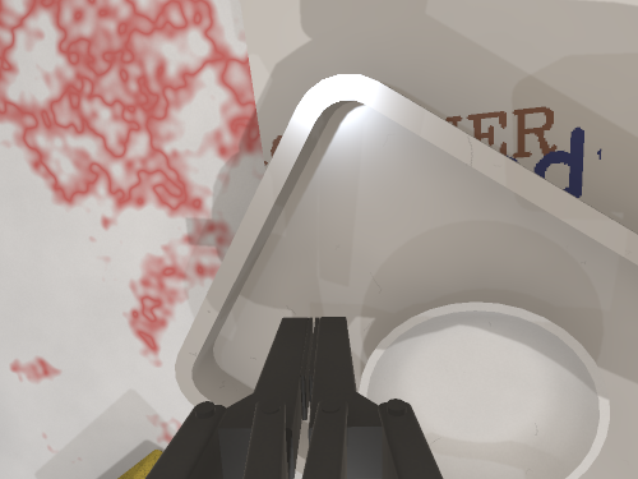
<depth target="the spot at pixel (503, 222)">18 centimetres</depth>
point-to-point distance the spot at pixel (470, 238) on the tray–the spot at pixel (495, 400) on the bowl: 7.5 centimetres.
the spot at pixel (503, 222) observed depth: 18 centimetres.
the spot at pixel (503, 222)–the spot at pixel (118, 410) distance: 23.7 centimetres.
